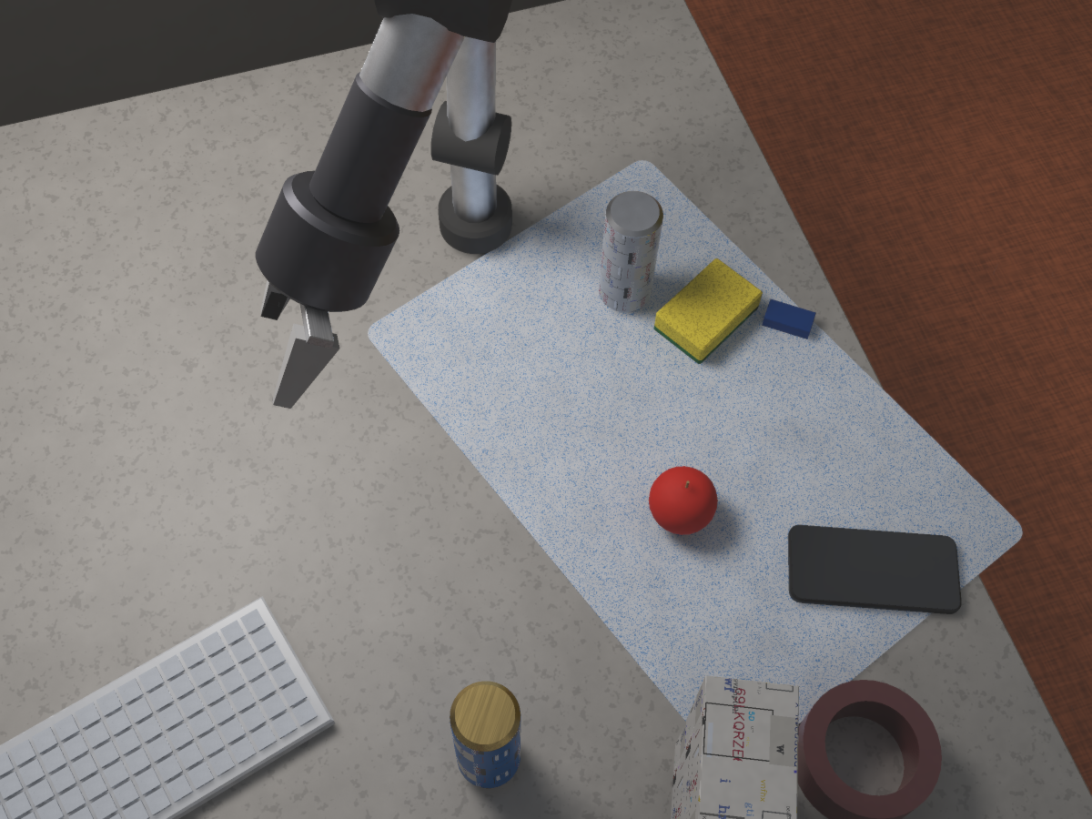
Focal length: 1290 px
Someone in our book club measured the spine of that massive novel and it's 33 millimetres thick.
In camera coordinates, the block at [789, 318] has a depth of 1271 millimetres.
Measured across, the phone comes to 73 millimetres.
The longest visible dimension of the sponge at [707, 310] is 98 millimetres.
